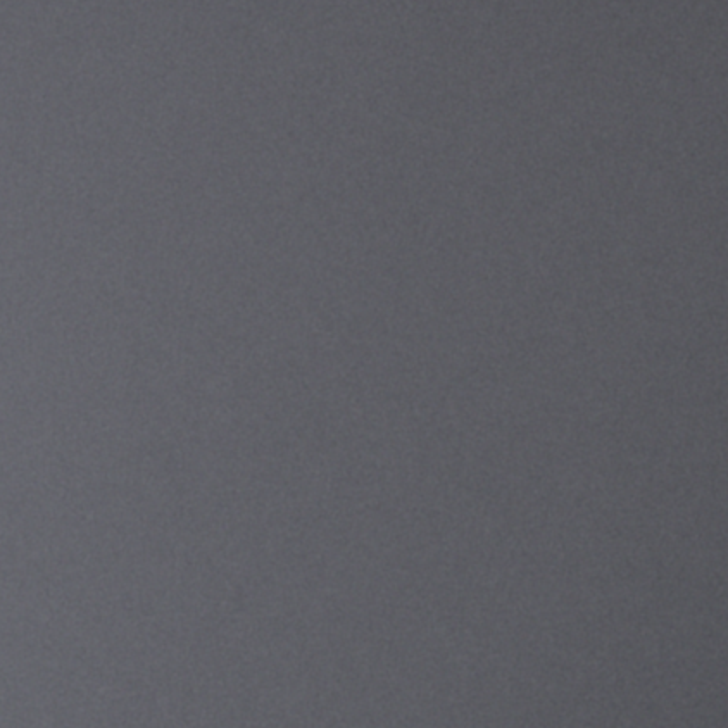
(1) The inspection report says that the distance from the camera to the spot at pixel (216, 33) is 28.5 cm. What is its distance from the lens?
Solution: 28.5 cm.
